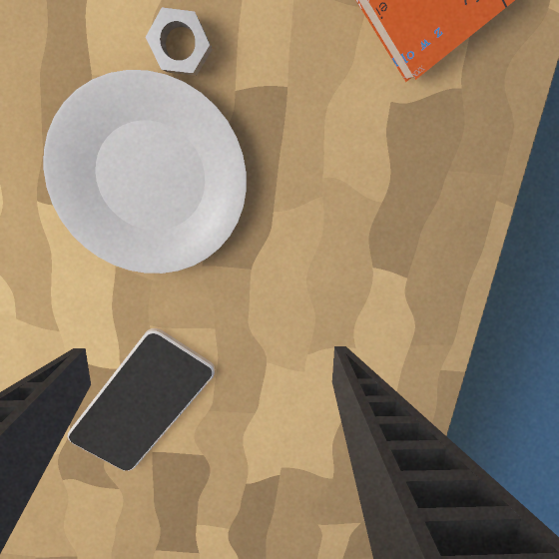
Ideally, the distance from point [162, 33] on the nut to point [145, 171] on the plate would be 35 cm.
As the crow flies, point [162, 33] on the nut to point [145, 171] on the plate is 10 cm.
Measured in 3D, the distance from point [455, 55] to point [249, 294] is 25 cm.
